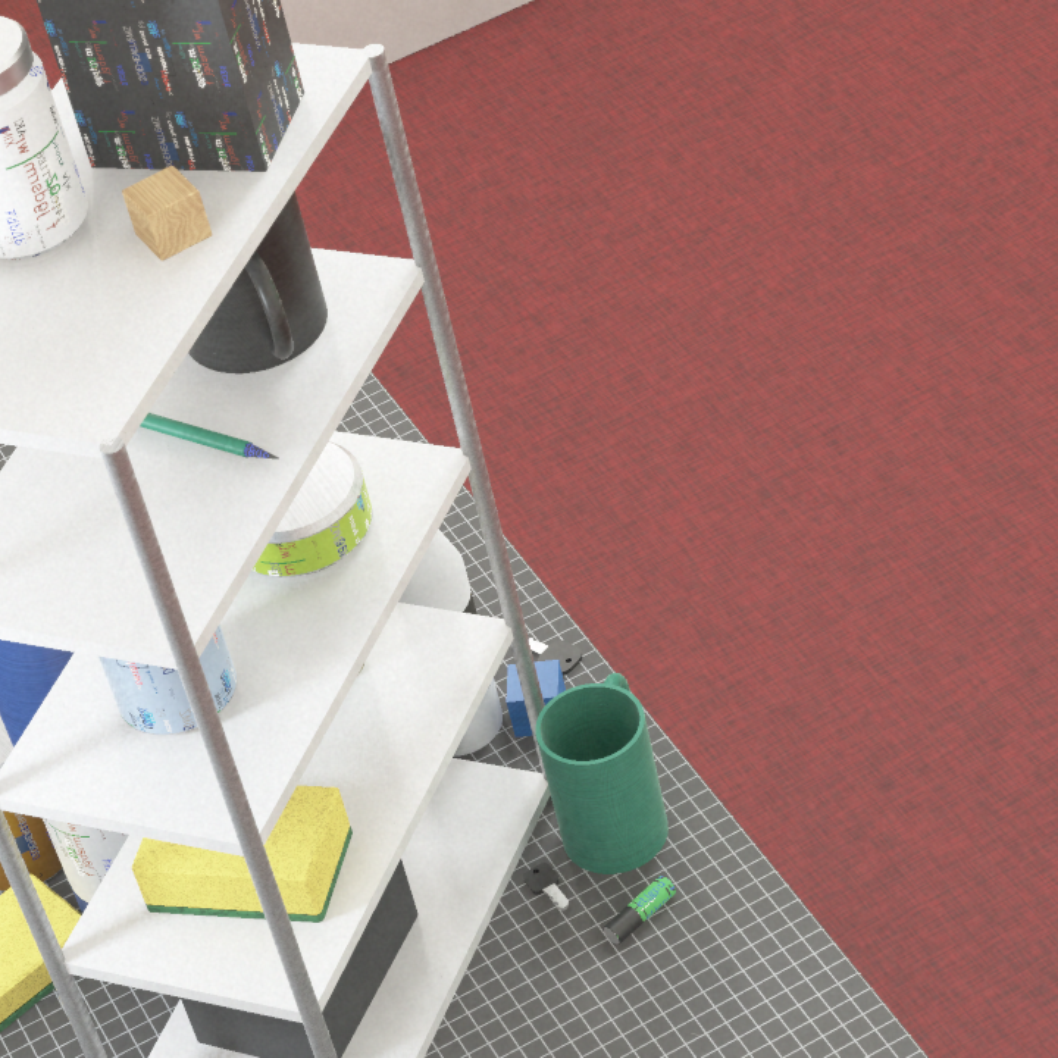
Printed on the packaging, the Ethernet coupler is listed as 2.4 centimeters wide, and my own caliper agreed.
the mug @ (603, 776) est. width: 7 centimeters
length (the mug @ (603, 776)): 12 centimeters
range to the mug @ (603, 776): 192 centimeters
